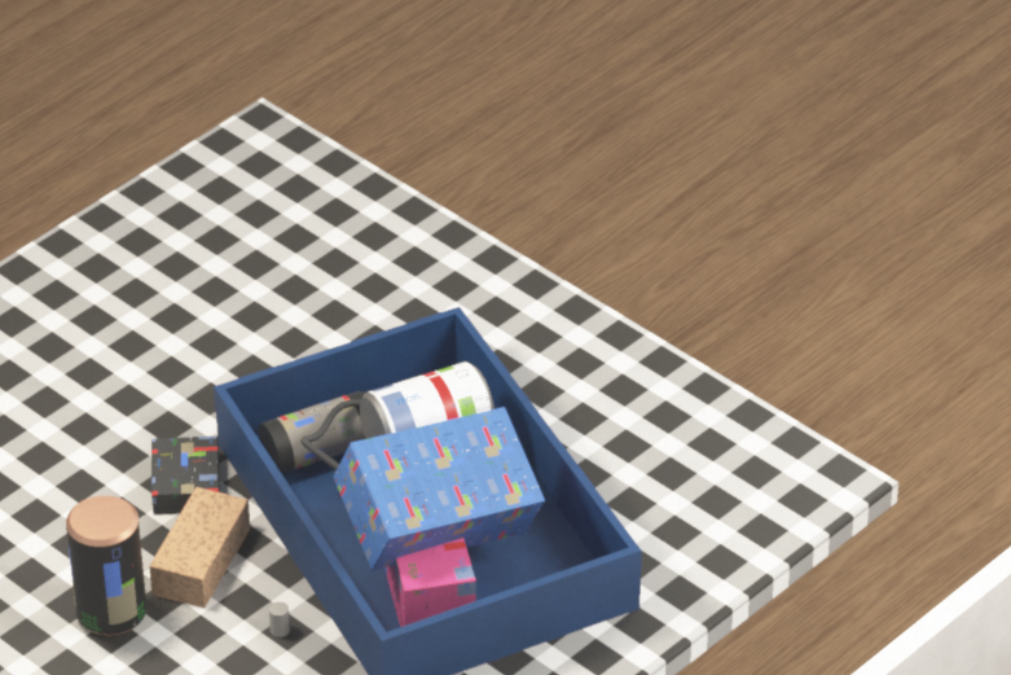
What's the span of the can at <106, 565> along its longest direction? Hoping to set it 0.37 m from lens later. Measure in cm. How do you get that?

Distance from the camera ≈ 362.1 cm
Endpoints: (99, 496), (112, 634)
Apparent span = √((112 - 99)² + (634 - 496)²) = 139 px
Focal length ≈ 3970 px
Actual span = distance from the camera × apparent span / focal length = 362.1 × 139 / 3970 = 12.7 cm
